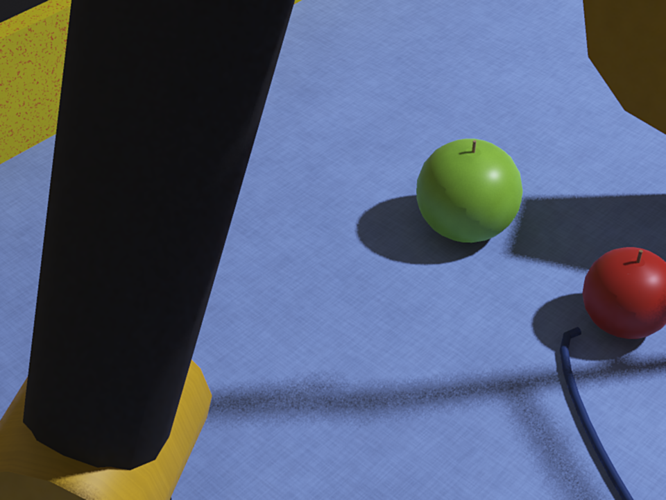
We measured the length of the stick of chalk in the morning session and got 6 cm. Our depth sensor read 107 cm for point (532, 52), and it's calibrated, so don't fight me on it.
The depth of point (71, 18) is 33.7 cm.
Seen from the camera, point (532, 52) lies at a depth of 107 cm.
